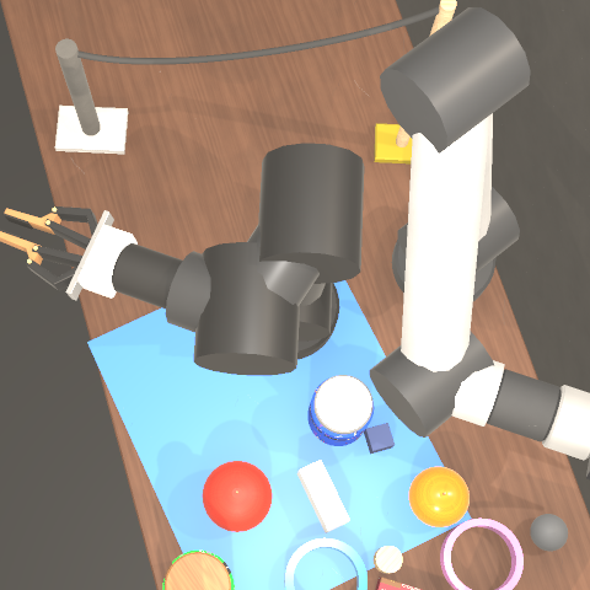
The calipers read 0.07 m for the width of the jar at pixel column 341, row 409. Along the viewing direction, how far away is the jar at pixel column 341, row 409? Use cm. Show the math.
True size = 7.0 cm (given)
Edges: (311, 400), (370, 420)
Size in the image = √((370 − 311)² + (420 − 400)²) = 62 px
Focal length ≈ 1110 px
Distance from the camera = focal length × true size / size in the image = 1110 × 7.0 / 62 = 125.3 cm
